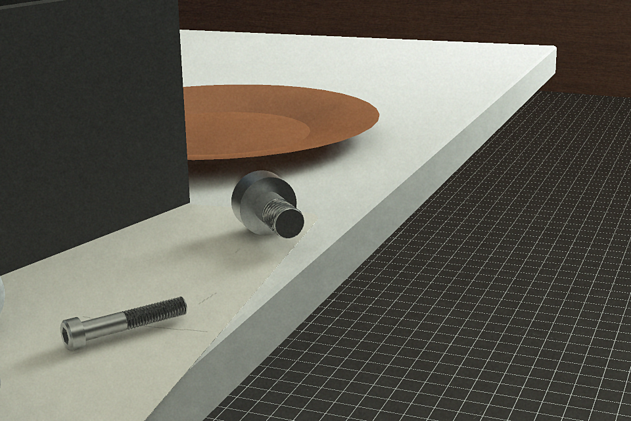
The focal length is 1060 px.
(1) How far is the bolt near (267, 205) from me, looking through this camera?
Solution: 514 mm, roughly.
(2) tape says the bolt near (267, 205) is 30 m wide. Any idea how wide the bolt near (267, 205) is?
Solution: About 30 mm, going by the photo. Is 30 m a typo?
